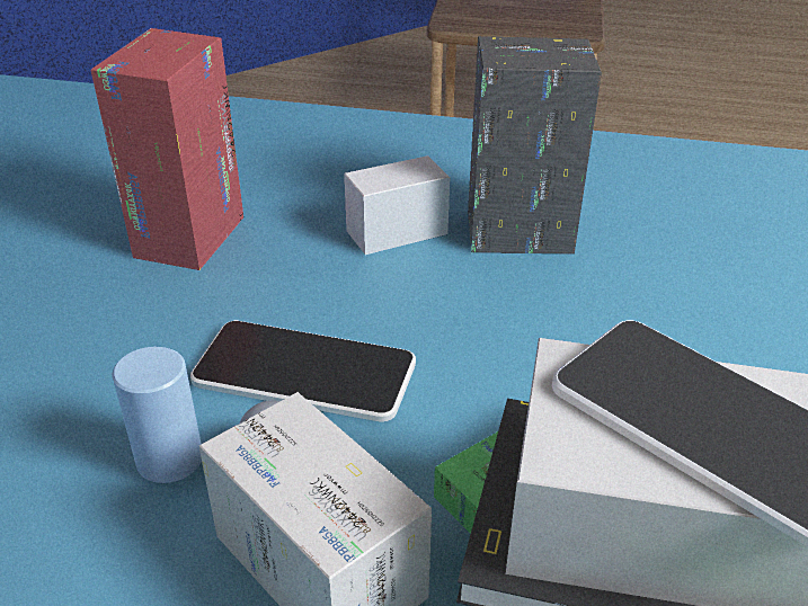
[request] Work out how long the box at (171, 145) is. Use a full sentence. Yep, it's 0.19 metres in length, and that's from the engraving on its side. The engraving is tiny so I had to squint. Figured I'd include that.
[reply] The overall length of the box at (171, 145) works out to 0.19 metres.
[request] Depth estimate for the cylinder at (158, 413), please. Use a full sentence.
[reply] The z-distance from the camera to the cylinder at (158, 413) is 0.531 metres.
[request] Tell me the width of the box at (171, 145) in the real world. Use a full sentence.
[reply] The true width of the box at (171, 145) is 0.104 metres.
